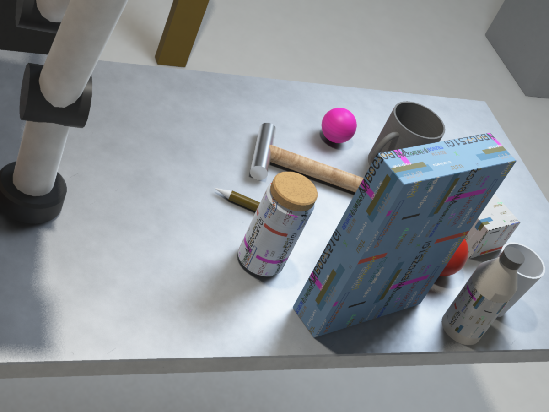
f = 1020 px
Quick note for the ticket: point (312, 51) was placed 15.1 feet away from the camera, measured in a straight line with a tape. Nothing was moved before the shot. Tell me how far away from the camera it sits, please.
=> 15.1 feet, as you mentioned.
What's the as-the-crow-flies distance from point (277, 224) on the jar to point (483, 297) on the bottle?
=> Straight line: 1.3 feet.
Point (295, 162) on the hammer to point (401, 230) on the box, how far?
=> I get 1.6 feet.
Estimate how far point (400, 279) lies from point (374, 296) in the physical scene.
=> 0.2 feet
